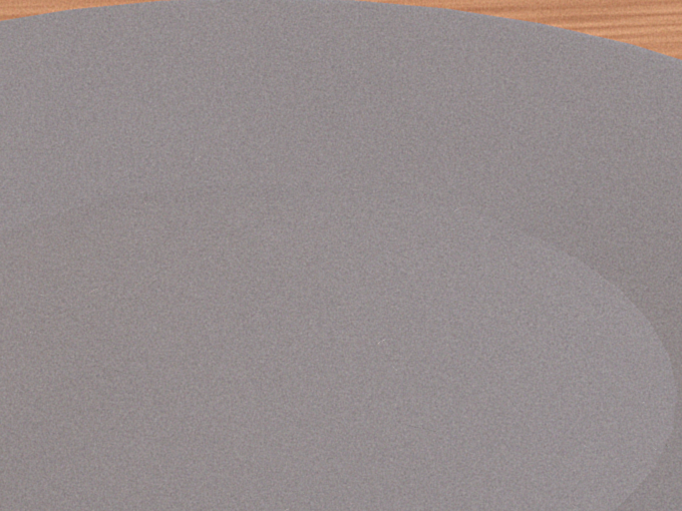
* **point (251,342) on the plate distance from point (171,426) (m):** 0.028
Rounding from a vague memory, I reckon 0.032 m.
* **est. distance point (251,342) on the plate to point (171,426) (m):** 0.028
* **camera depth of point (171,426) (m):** 0.302
